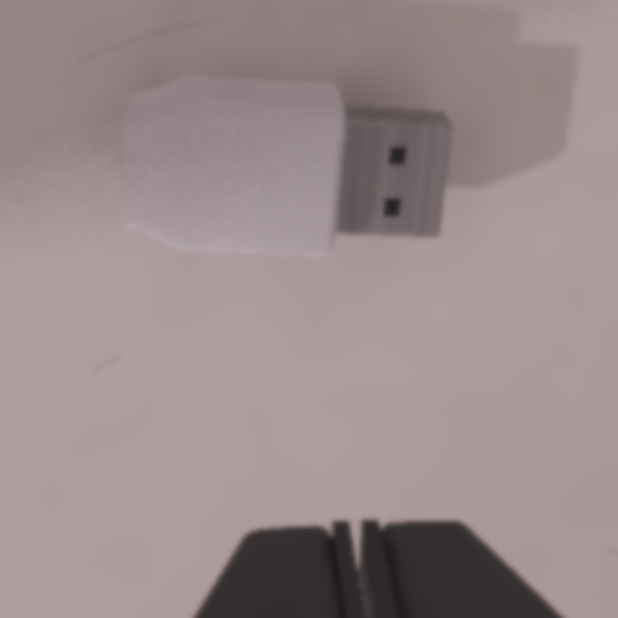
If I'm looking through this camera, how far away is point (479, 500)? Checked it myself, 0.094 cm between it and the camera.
I think there's been a mix-up: it looks like 16.3 cm, not 0.094 cm.

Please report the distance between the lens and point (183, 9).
~13.5 cm

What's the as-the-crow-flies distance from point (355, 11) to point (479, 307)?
~3.7 cm

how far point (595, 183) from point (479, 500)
~4.1 cm

